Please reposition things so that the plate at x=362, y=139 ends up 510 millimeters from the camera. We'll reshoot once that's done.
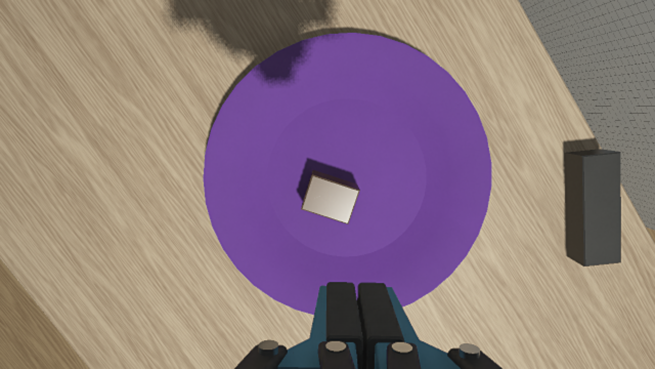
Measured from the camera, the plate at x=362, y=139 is 433 millimeters away.
